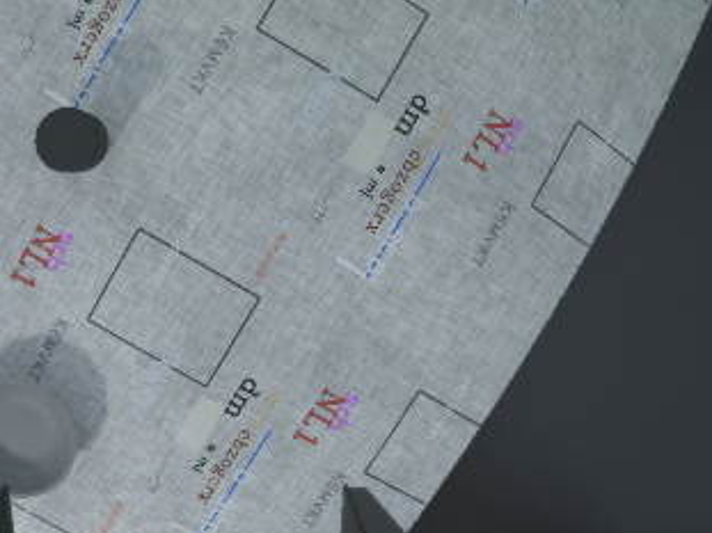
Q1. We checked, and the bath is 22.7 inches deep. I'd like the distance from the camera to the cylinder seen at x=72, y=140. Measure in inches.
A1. 14.9

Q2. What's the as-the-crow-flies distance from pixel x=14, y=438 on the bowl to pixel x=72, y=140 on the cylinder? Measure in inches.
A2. 7.8

